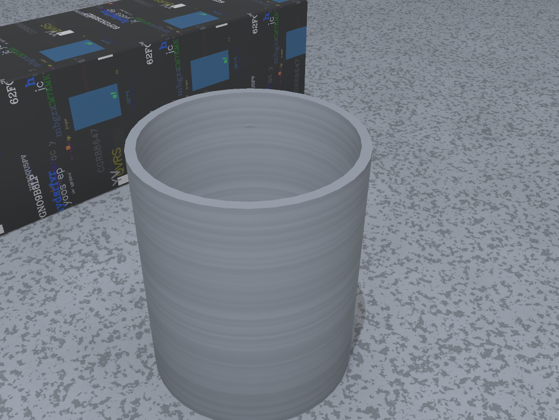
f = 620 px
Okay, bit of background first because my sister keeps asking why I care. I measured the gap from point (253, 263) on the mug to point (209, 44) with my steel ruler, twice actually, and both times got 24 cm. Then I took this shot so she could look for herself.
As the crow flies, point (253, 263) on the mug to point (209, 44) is 24 cm.
